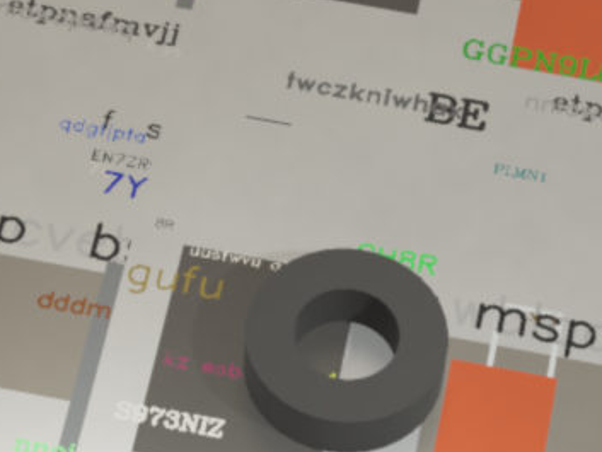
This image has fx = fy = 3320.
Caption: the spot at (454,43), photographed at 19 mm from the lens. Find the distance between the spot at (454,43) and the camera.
I think there's been a mix-up: it looks like 1085 mm, not 19 mm.
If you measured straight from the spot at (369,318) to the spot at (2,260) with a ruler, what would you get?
116 mm
